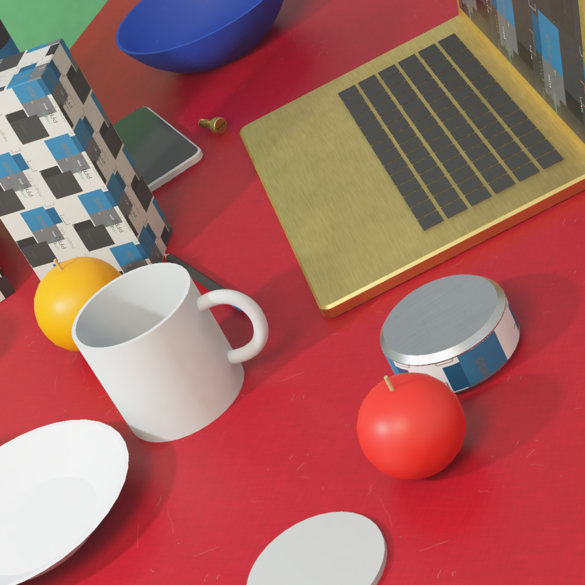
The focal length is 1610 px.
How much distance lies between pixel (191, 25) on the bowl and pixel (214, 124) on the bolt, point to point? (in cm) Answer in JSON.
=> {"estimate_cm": 23.8}
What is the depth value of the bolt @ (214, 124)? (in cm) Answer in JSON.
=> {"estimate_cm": 142}
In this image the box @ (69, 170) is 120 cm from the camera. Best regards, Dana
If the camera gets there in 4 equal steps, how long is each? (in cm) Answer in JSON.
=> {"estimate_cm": 30}
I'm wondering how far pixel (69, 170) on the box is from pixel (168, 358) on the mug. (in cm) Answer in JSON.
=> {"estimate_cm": 23.2}
